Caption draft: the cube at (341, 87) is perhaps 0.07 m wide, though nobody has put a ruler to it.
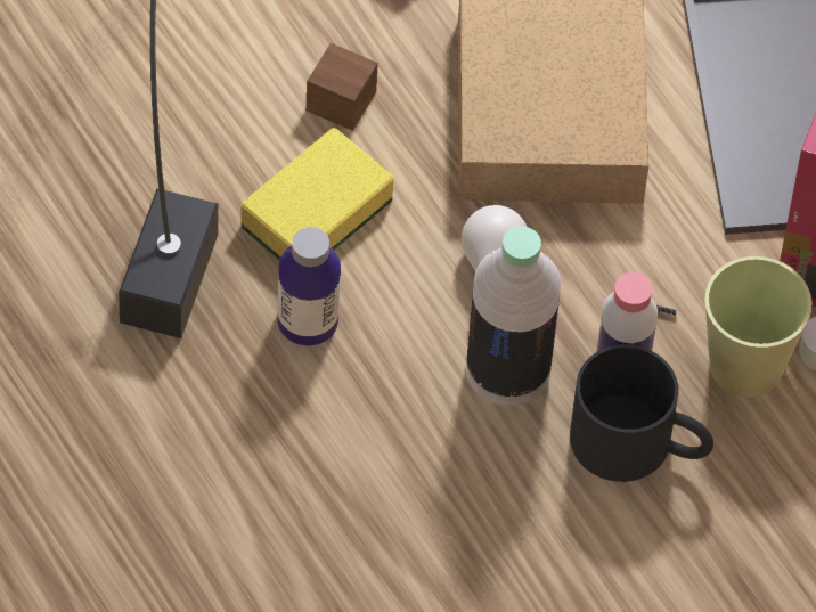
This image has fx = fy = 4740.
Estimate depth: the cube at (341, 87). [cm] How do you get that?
True span ≈ 5.5 cm
Endpoints: (311, 73), (371, 99)
Span in the image = √((371 - 311)² + (99 - 73)²) = 65 px
Distance = focal length × true span / span in the image = 4740 × 5.5 / 65 = 401.1 cm
